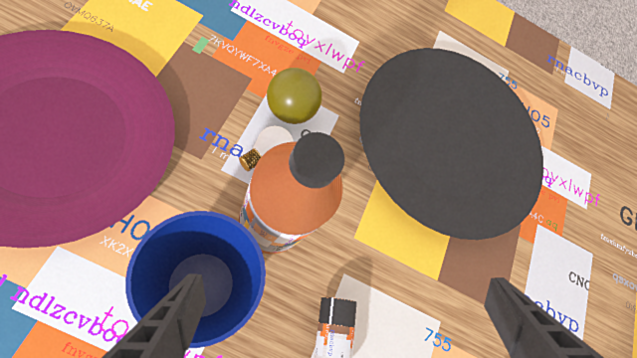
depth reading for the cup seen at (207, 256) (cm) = 34.4
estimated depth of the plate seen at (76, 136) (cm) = 34.6
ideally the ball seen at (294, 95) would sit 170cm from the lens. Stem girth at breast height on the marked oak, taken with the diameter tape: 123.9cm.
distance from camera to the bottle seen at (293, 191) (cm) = 23.1
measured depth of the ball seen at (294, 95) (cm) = 36.4
